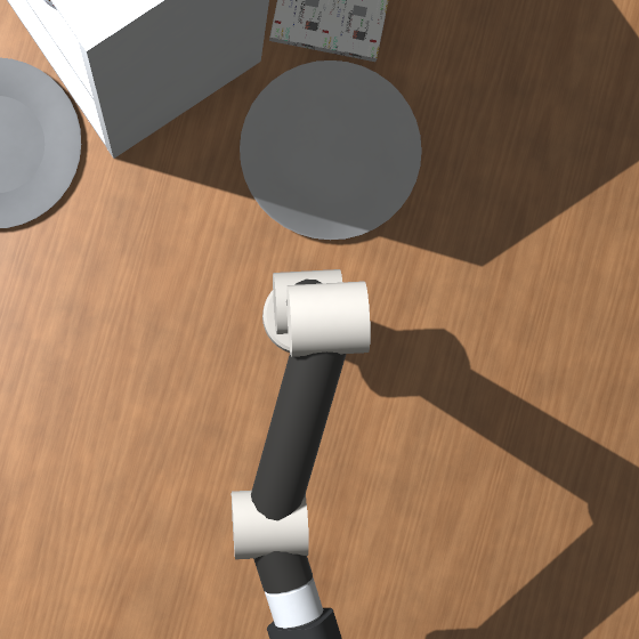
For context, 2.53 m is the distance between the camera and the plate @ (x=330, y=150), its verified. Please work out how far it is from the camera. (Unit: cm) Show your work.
Distance from the camera ≈ 253.0 cm (your figure)
No estimate is needed, so the answer is 253.0 cm.
